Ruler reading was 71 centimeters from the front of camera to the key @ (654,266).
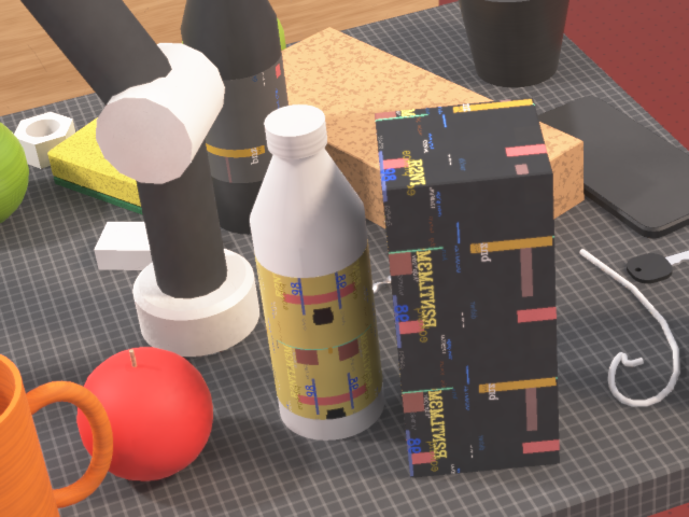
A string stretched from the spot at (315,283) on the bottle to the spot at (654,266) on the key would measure 19 centimeters.
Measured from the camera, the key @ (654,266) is 71 centimeters away.
